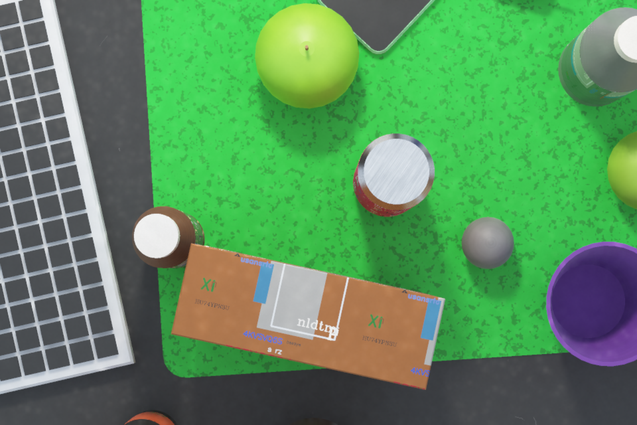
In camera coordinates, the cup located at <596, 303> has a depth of 1103 millimeters.
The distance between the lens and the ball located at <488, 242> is 1069 millimeters.
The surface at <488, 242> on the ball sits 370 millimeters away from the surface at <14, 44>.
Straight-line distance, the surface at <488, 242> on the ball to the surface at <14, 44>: 370 millimeters.
